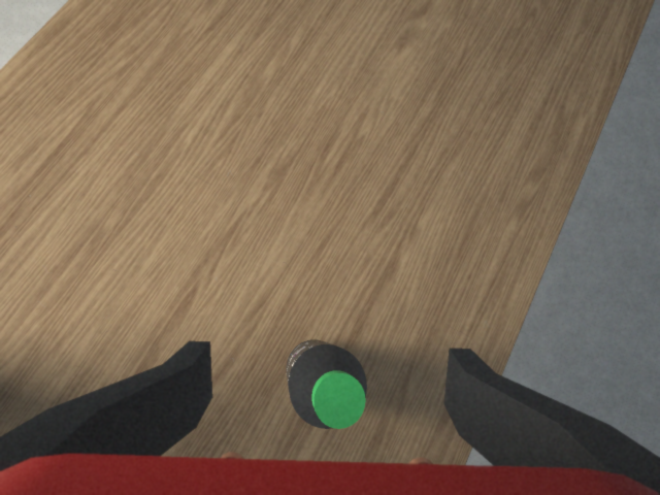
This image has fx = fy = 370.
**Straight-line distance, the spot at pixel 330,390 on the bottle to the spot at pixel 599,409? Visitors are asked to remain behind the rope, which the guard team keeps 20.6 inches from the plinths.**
Estimated: 50.7 inches.

